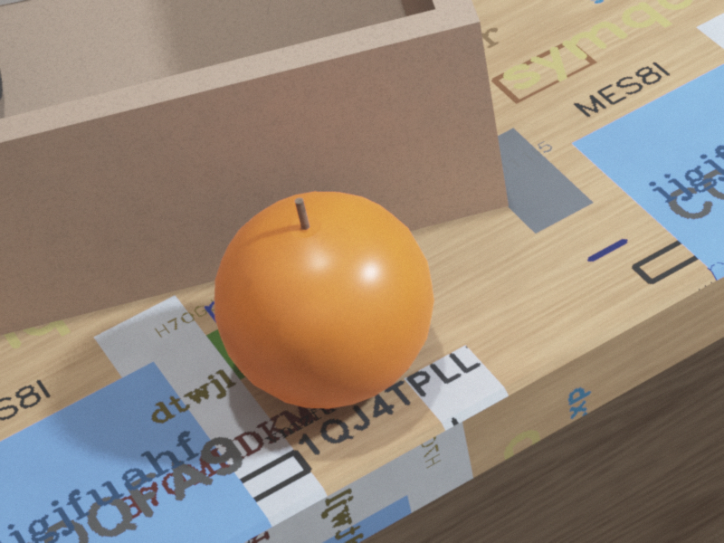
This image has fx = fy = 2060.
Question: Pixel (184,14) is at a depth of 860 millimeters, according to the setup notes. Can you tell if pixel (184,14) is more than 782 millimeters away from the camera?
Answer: Yes

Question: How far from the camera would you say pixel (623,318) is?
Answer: Approximately 701 millimeters

